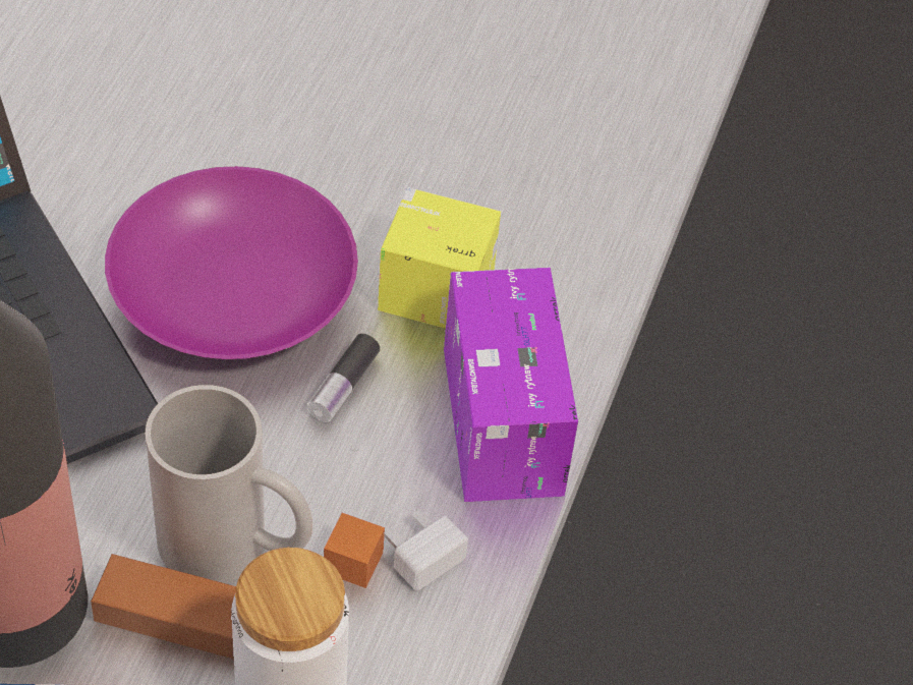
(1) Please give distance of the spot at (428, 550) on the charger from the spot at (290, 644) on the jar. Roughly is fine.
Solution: Estimated: 17 cm.
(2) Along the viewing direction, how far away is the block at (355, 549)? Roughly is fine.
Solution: 122 cm from the camera.
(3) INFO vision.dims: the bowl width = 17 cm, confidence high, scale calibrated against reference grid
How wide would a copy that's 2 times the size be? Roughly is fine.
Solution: Going by the figure you gave, it's 34 cm.
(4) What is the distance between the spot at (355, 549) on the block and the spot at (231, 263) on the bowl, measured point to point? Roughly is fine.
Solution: 26 cm
